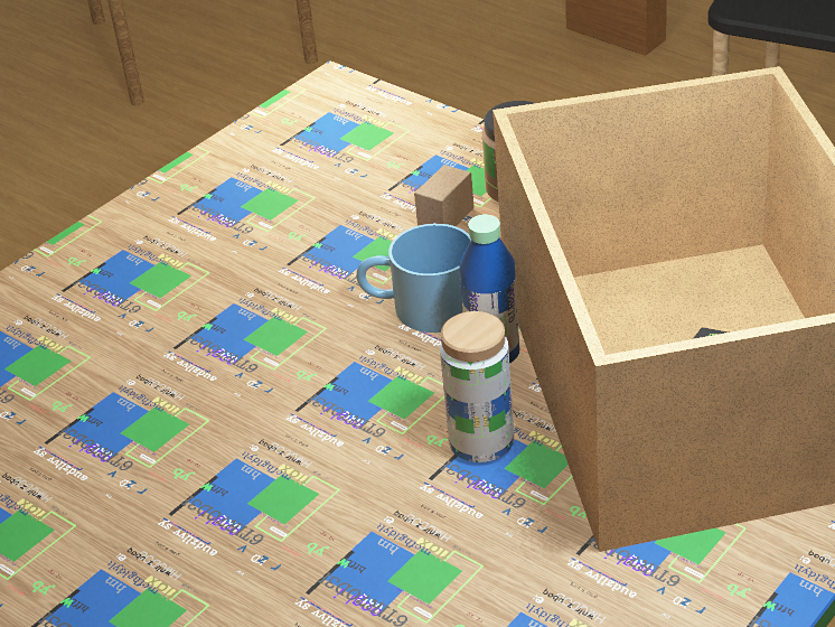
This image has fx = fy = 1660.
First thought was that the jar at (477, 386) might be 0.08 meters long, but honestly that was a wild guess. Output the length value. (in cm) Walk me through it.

Distance: about 153.7 cm
Edges: (471, 311), (481, 461)
Span in pixels = sqrt((481 - 471)^2 + (461 - 311)^2) = 150 px
Actual span = distance * span in pixels / focal length = 153.7 * 150 / 1660 = 13.9 cm
